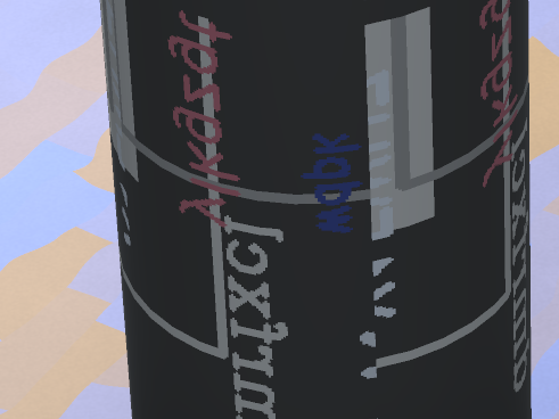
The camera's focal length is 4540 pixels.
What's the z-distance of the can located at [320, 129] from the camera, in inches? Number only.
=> 26.6
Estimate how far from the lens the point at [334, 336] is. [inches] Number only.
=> 27.6
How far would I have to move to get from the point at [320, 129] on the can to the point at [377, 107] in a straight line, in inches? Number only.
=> 0.4
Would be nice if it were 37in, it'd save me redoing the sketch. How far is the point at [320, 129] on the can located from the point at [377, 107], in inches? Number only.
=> 0.4
